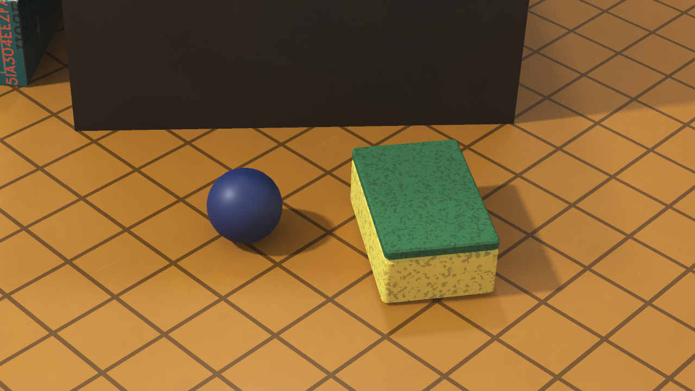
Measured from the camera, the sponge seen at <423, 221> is 710 millimetres away.
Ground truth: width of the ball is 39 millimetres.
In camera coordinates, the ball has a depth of 726 millimetres.
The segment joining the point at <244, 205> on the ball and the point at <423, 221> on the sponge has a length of 92 millimetres.
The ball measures 39 millimetres across.
